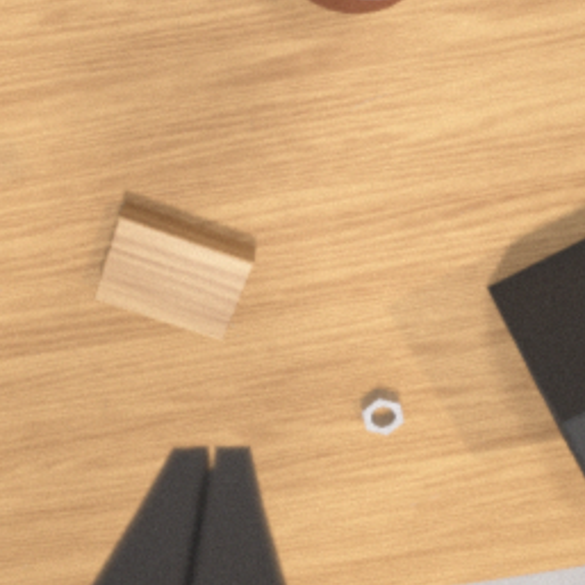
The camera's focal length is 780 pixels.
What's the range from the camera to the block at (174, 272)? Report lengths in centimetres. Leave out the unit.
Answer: 28.7
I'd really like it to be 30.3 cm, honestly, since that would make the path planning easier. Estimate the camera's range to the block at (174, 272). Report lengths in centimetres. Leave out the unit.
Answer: 28.7
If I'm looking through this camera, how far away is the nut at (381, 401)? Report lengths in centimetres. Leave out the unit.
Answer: 32.4
